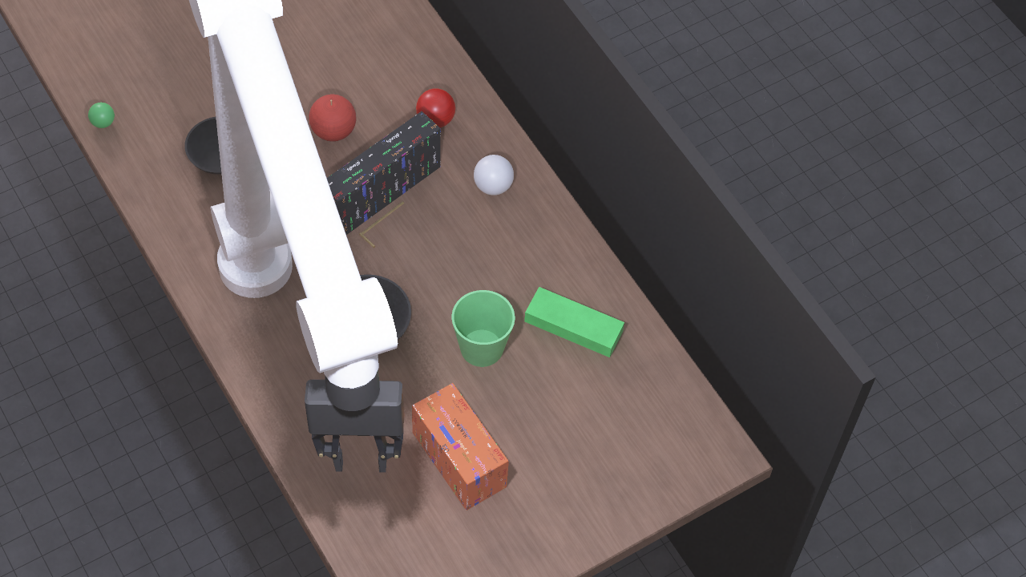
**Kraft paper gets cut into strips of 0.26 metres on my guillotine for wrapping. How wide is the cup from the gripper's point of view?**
The cup: about 0.08 metres.

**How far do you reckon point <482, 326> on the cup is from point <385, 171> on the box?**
Close to 0.25 metres.

